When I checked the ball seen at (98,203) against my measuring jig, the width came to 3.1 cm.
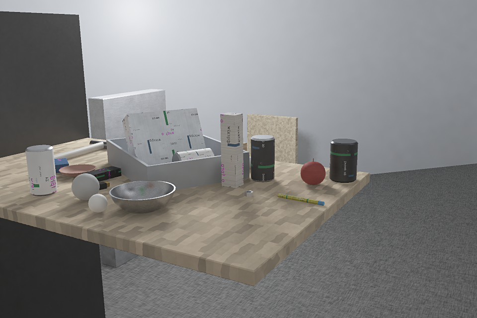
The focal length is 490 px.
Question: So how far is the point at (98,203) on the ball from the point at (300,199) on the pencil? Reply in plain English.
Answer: I get 35.4 cm.

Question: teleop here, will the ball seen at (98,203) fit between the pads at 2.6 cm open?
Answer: no

